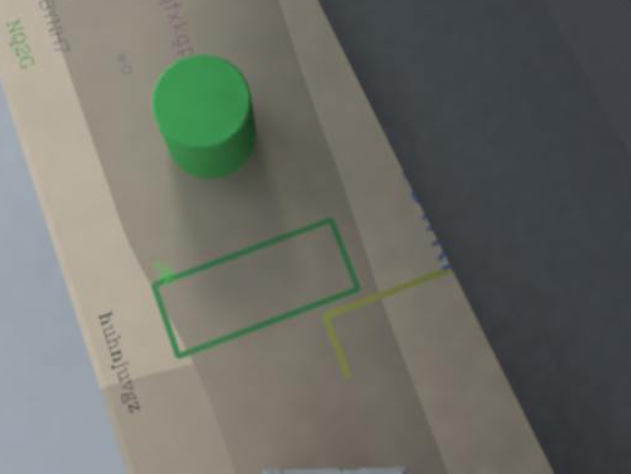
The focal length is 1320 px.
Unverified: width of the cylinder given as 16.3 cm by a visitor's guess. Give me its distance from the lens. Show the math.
True span ≈ 2.3 cm
Opposite edges: (159, 128), (252, 105)
Apparent span = √((252 − 159)² + (128 − 105)²) = 96 px
Depth = focal length × true span / apparent span = 1320 × 2.3 / 96 = 31.6 cm
